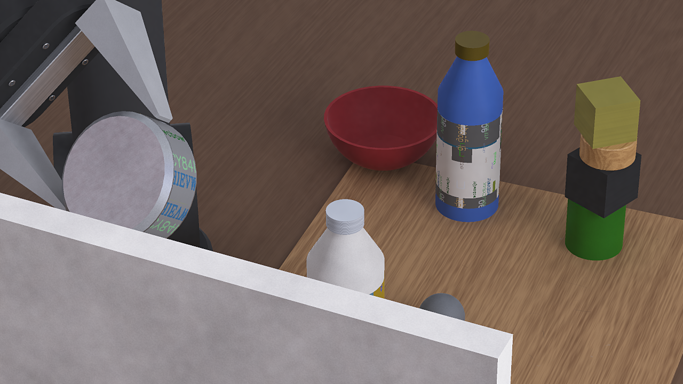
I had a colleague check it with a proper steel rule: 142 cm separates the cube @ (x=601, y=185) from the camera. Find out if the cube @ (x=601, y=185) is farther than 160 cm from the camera no
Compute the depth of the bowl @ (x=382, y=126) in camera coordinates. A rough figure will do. 160 cm
